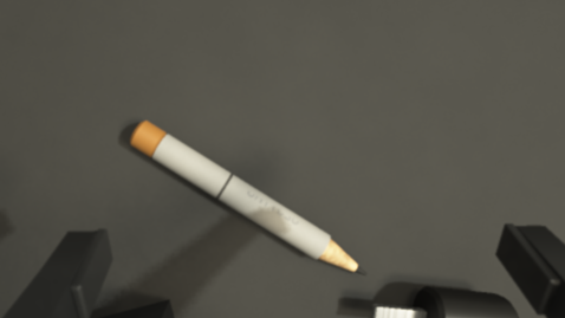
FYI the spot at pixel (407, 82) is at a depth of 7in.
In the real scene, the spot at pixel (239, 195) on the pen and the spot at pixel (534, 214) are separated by 4in, point to point.
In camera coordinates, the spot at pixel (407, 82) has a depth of 7in.
